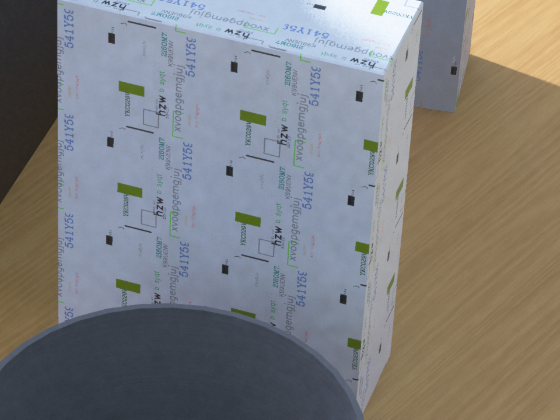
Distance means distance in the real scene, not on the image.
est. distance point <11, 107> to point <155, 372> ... 0.22 metres
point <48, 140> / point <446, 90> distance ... 0.22 metres
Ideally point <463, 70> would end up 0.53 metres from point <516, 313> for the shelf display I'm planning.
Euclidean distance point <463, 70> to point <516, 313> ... 0.2 metres
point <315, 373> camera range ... 1.23 metres
